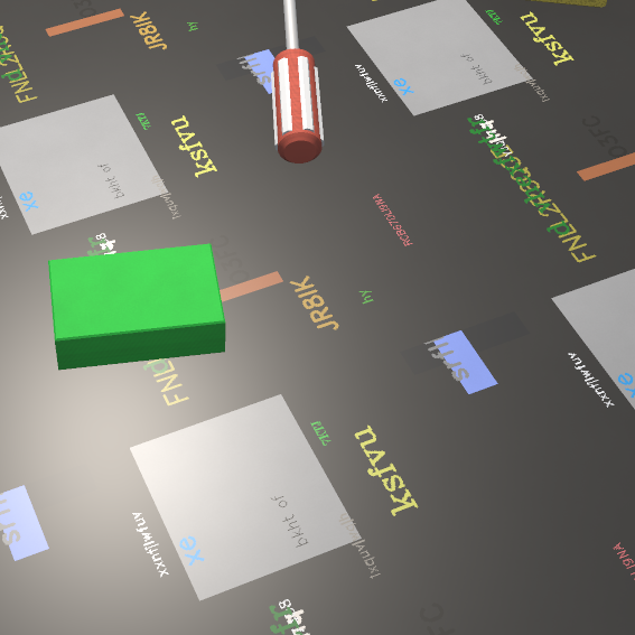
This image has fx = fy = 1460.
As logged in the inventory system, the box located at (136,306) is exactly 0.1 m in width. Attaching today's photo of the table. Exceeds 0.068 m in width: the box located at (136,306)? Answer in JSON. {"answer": true}
